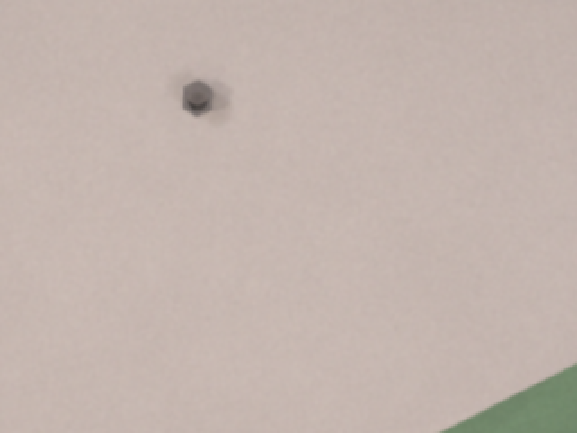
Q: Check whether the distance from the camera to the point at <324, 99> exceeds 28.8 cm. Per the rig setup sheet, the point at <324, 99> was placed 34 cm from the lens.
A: Yes
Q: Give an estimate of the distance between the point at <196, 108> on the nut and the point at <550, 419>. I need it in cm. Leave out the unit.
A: 29.3
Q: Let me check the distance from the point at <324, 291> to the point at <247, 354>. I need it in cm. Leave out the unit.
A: 5.7
